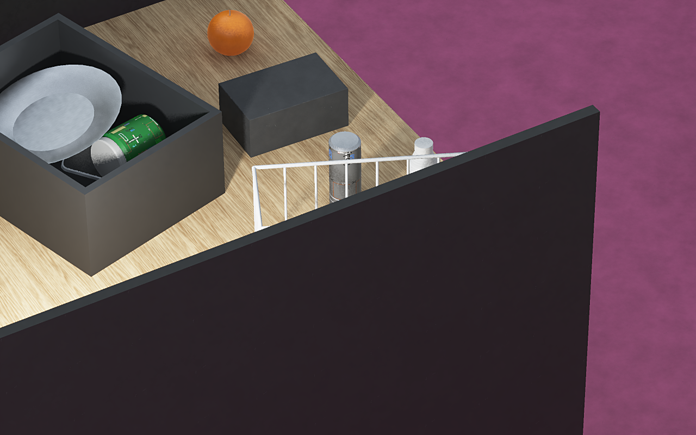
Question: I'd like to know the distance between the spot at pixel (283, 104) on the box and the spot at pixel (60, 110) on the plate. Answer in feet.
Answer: 1.2

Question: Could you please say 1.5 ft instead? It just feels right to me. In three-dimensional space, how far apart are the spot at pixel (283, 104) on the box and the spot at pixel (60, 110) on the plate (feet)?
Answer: 1.2

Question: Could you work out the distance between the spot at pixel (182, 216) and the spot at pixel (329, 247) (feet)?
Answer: 2

